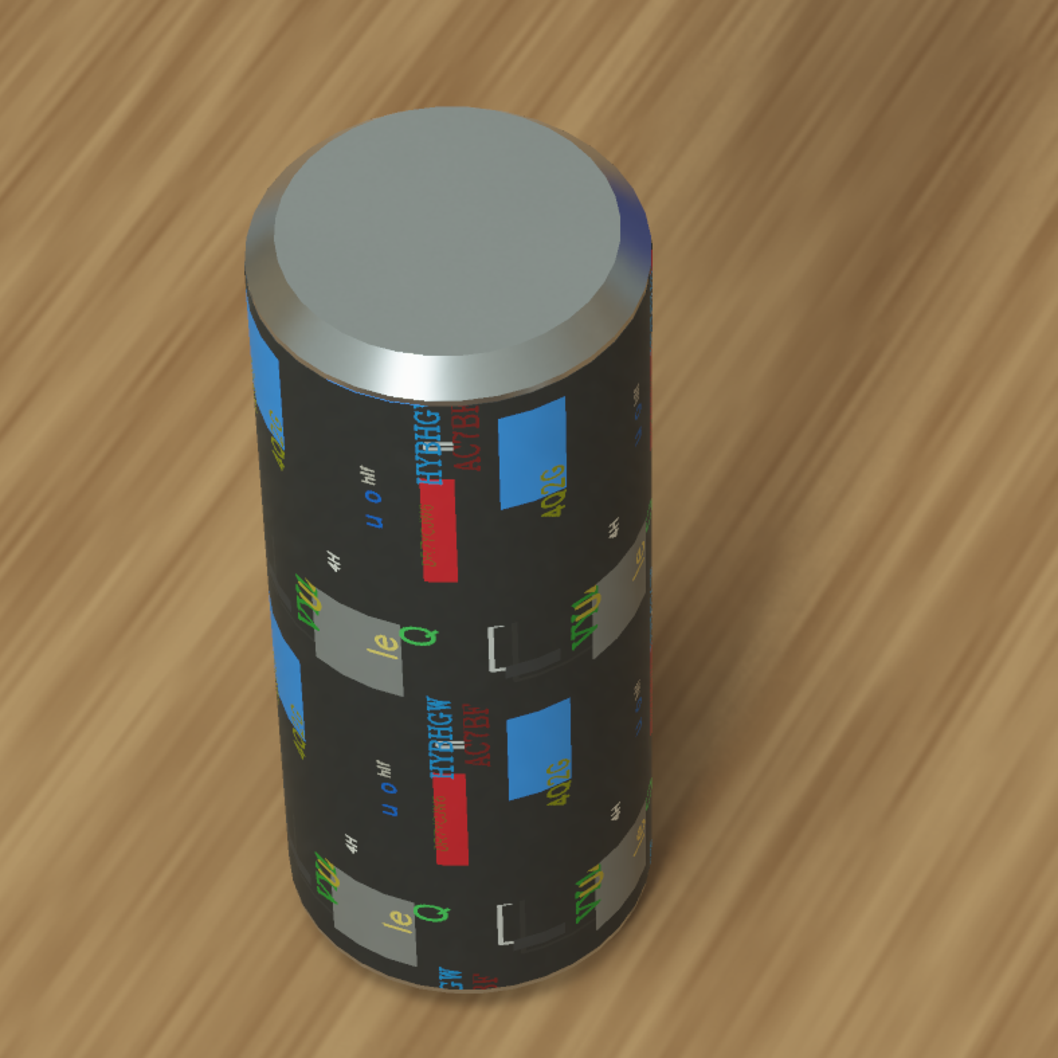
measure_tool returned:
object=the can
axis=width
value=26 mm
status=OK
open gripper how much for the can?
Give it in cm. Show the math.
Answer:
True span ~ 2.6 cm (given)
No estimate is needed, so the answer is 2.6 cm.
